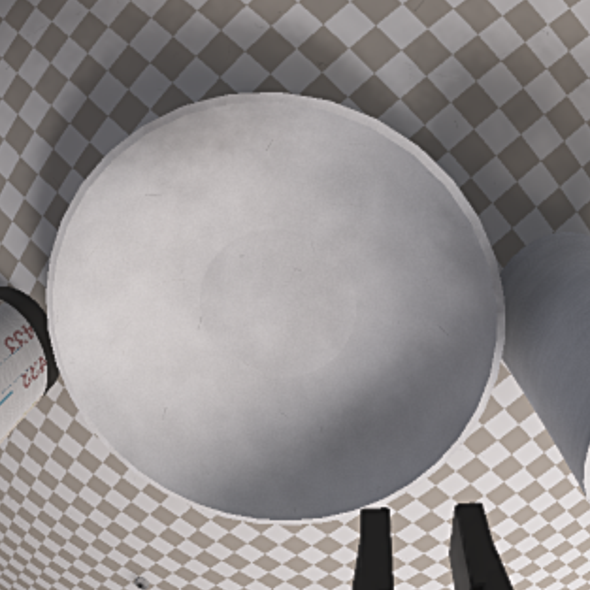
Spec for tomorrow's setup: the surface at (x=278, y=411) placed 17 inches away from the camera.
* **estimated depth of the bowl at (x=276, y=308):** 7.7 inches
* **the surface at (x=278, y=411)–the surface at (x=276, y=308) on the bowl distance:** 2 inches
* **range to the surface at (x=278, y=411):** 8.2 inches
